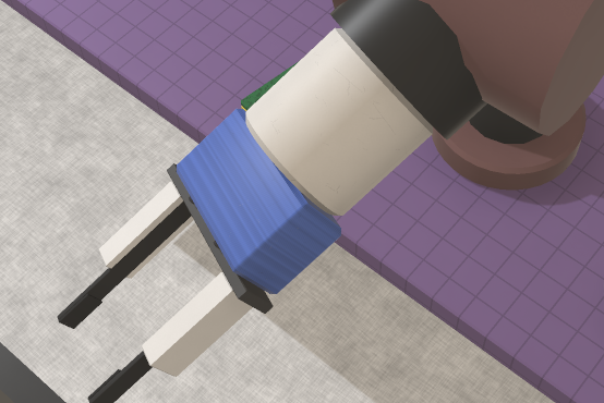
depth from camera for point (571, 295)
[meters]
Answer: Somewhere near 0.881 m.
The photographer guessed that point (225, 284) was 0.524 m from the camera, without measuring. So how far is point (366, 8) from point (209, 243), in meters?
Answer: Roughly 0.136 m in a straight line.
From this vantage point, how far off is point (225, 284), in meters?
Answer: The camera is 0.484 m from point (225, 284).
